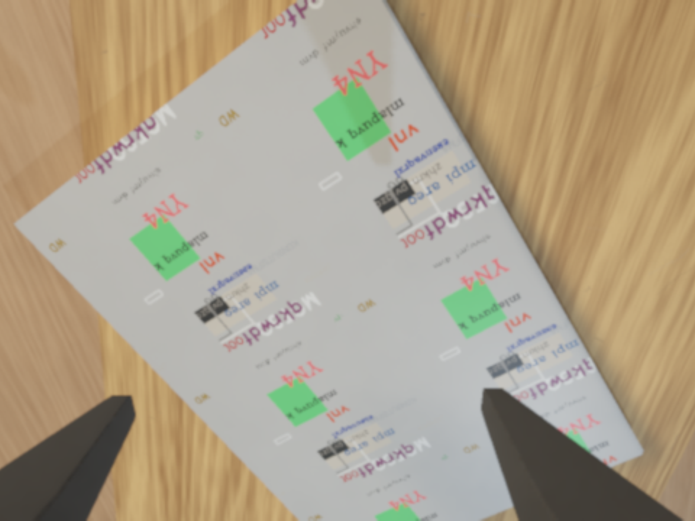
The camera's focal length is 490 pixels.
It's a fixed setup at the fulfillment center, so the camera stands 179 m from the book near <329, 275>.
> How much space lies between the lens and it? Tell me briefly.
Roughly 179 millimetres. The 179 m figure must have the wrong number or unit.
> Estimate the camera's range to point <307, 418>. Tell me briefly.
Maybe 206 millimetres.
